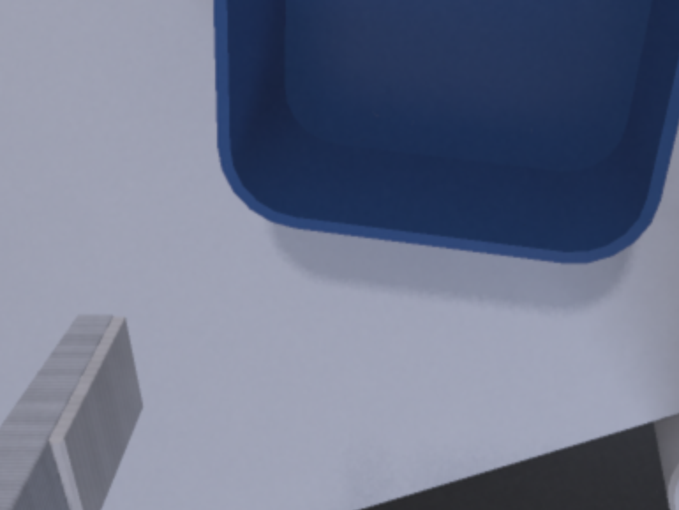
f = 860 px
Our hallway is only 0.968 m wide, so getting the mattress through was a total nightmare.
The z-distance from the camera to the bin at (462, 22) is 0.376 m.
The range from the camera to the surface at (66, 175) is 0.458 m.
